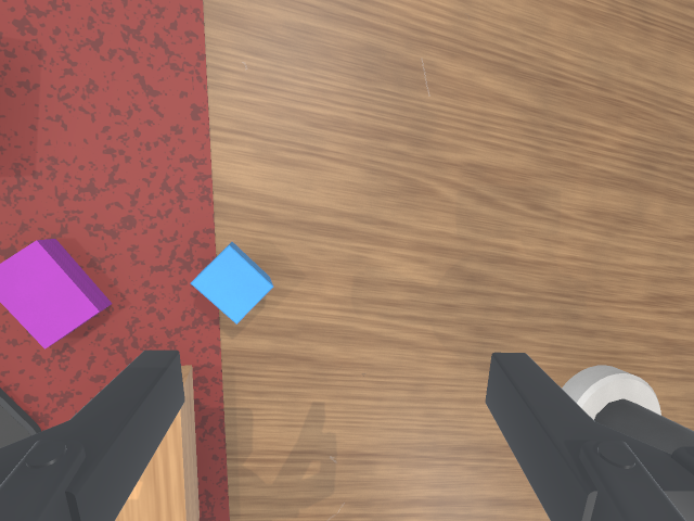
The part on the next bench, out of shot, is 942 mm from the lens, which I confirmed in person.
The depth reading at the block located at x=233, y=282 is 210 mm.
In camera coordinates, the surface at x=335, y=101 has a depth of 257 mm.
